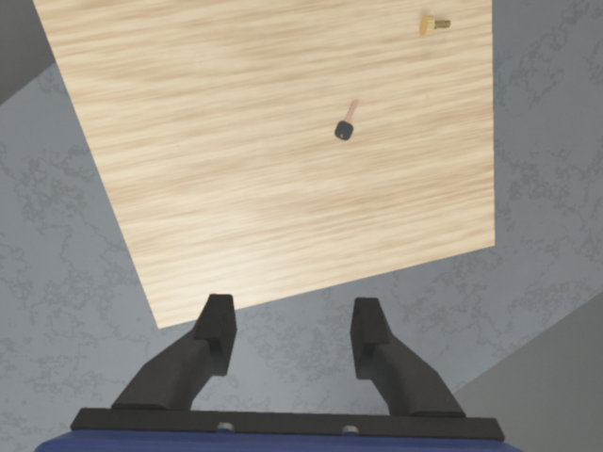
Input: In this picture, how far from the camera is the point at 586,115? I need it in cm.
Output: 41.2 cm
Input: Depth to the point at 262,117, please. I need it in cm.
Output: 35.5 cm
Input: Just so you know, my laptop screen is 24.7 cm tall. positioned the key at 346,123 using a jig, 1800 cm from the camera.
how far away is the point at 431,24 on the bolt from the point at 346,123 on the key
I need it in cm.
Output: 13.2 cm
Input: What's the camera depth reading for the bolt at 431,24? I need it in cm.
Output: 33.6 cm
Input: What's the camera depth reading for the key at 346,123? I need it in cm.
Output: That 1800 cm doesn't fit this picture. I'd estimate 36.7 cm.
